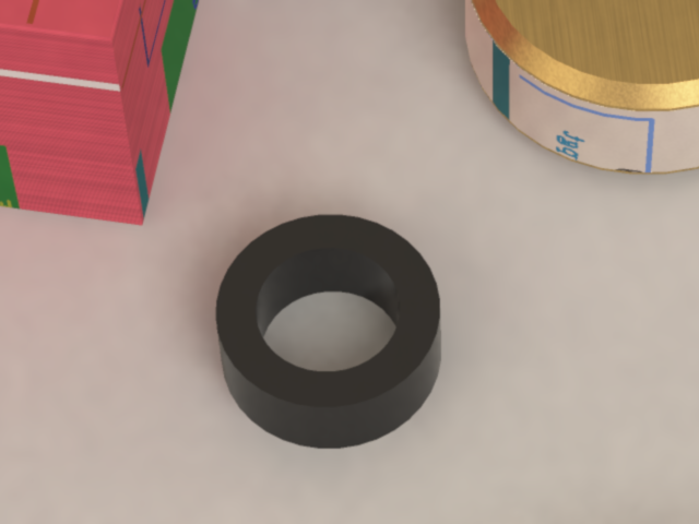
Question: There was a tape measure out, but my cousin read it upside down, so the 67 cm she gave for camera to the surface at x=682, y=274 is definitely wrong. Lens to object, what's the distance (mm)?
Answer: Close to 765 mm.

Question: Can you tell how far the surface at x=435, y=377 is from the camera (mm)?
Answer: Around 751 mm.

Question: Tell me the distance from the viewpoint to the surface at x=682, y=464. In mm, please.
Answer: Somewhere near 740 mm.

